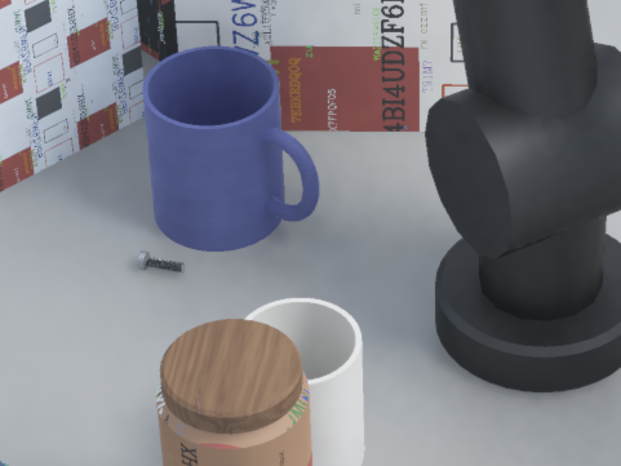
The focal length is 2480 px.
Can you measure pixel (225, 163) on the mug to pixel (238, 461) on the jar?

Around 0.284 meters

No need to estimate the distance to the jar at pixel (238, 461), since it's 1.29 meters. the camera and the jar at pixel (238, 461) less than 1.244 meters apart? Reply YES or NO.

NO

